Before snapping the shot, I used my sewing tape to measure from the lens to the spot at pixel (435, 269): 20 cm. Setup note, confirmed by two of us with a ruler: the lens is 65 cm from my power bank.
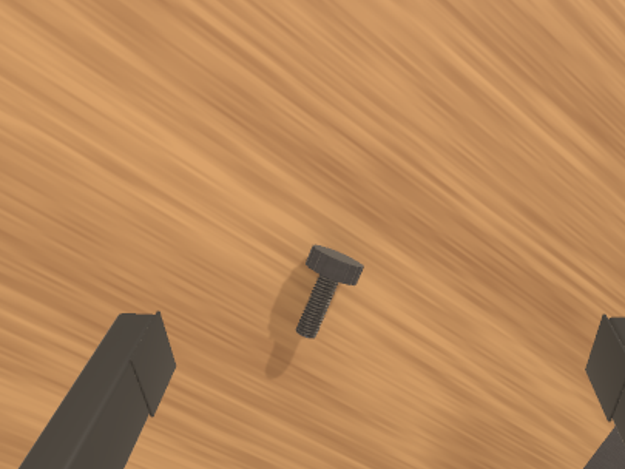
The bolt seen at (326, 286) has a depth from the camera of 18 cm.
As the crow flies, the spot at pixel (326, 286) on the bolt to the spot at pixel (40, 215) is 9 cm.
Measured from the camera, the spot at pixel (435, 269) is 20 cm away.
